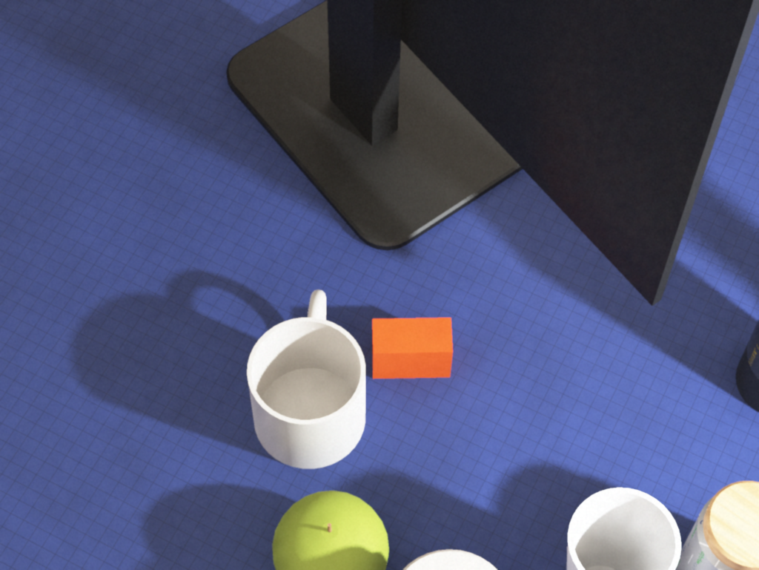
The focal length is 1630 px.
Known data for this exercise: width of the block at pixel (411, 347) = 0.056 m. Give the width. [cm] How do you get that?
Physical size ≈ 5.6 cm, as given
So the width is 5.6 cm.
